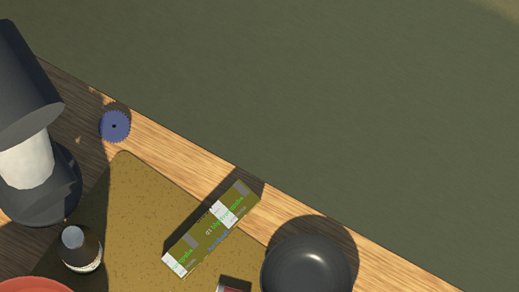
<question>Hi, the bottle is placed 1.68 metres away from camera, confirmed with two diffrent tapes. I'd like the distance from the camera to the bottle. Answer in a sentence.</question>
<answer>It's 1.68 metres away.</answer>
